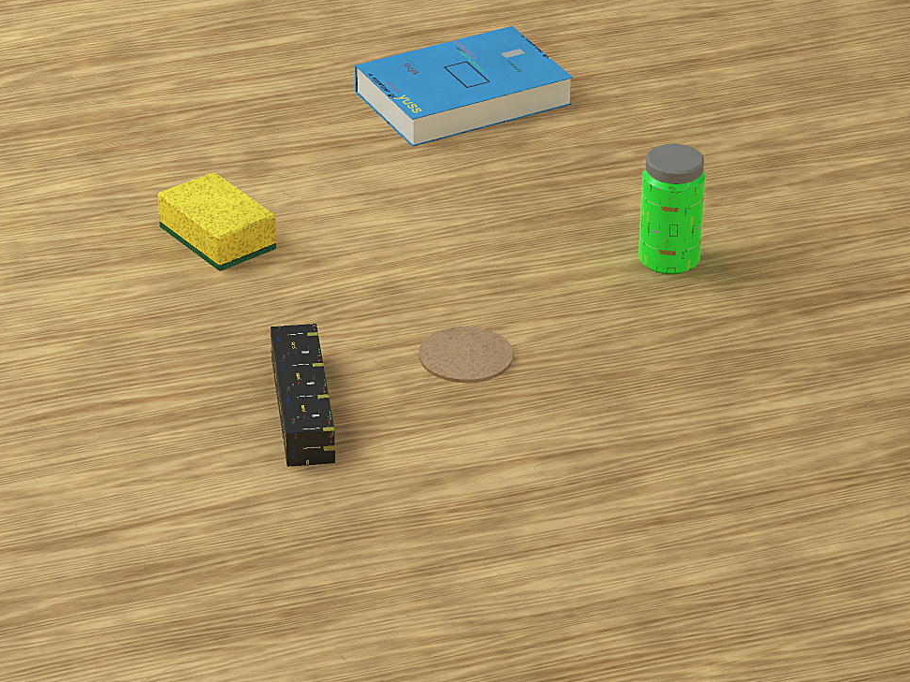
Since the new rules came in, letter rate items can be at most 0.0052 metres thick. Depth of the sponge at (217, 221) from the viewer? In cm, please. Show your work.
Actual size ~ 12.0 cm
Endpoints: (172, 187), (262, 254)
Size in the image = sqrt((262 - 172)**2 + (254 - 187)**2) = 112 px
Focal length ~ 2950 px
Depth = focal length * actual size / size in the image = 2950 * 12.0 / 112 = 316.1 cm
